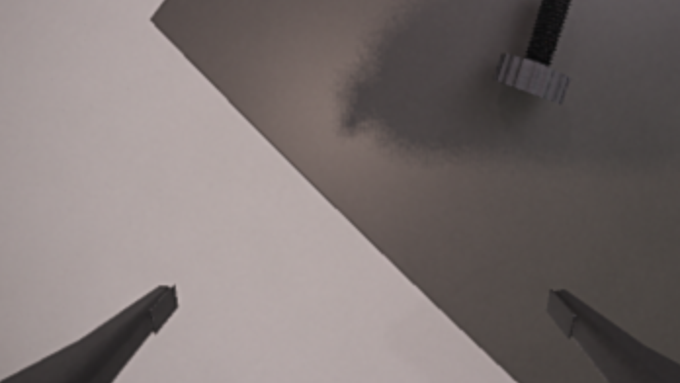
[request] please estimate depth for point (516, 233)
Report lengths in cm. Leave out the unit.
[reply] 25.9
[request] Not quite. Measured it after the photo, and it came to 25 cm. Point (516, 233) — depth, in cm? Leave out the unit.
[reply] 25
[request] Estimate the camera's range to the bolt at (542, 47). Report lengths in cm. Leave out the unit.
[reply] 19.6
